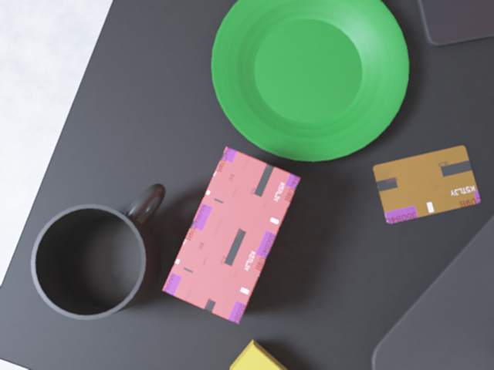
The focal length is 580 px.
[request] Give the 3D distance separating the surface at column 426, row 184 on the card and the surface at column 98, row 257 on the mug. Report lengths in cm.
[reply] 29.9 cm
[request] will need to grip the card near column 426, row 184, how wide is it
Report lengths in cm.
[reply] 5.3 cm
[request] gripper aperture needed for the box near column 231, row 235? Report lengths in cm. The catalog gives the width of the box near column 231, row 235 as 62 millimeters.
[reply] 6.2 cm
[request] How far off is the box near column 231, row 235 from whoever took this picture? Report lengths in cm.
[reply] 44.6 cm
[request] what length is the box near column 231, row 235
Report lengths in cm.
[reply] 12 cm
